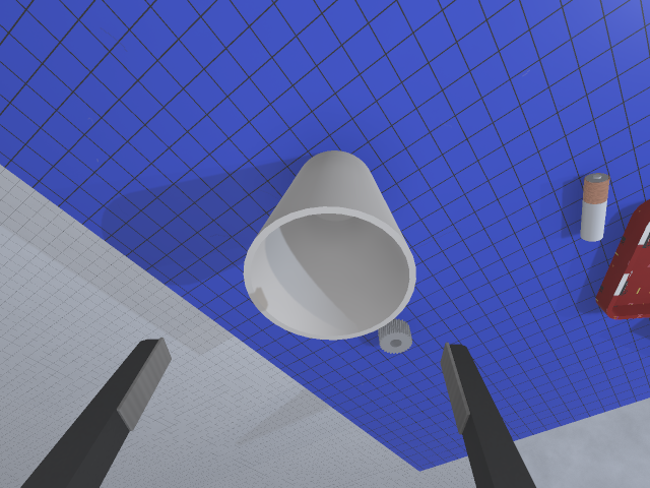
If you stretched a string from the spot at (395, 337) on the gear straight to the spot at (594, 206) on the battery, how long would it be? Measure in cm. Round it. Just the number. 18
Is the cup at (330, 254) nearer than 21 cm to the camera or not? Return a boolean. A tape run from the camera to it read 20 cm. true
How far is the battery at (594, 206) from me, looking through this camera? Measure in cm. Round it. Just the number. 20
